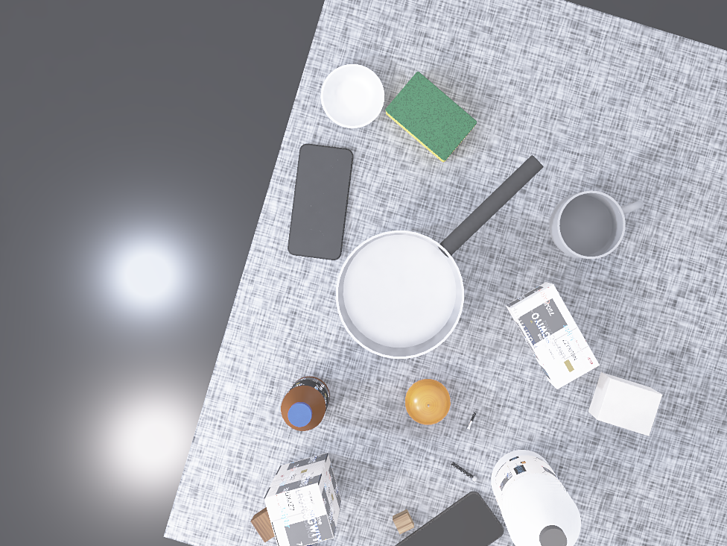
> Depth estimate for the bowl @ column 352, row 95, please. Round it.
1.5 meters
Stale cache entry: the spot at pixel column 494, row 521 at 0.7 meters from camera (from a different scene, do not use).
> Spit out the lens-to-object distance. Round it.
1.5 meters
